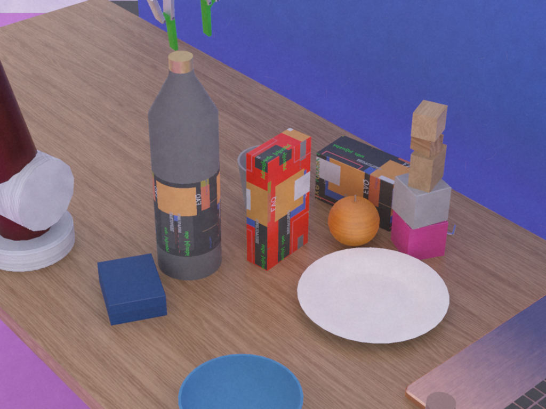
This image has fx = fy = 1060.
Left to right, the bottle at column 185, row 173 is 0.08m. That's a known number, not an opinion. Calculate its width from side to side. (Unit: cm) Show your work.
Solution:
Real size ≈ 8.0 cm (from the question)
No estimate is needed, so the answer is 8.0 cm.
